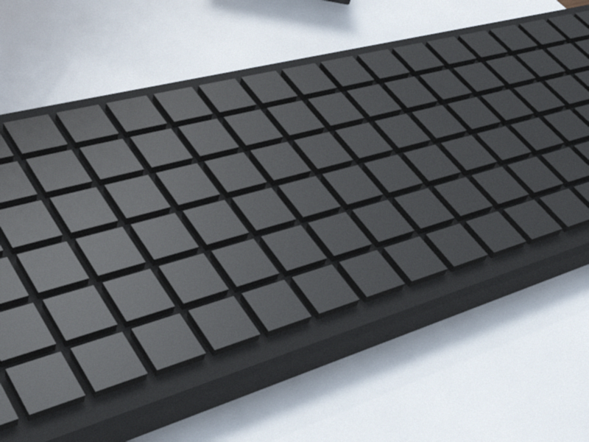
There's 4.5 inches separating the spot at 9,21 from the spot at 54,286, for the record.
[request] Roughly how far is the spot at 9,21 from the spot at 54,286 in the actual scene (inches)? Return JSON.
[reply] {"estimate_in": 4.5}
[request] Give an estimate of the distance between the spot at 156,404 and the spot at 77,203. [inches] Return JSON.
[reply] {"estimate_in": 2.2}
